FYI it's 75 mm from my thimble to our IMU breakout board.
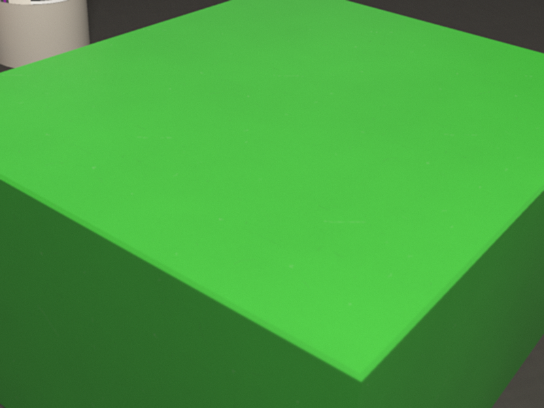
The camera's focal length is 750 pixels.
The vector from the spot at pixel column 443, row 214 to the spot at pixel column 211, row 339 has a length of 61 mm.
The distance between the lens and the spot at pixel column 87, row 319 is 175 mm.
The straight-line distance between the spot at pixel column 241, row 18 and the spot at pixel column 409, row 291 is 164 mm.
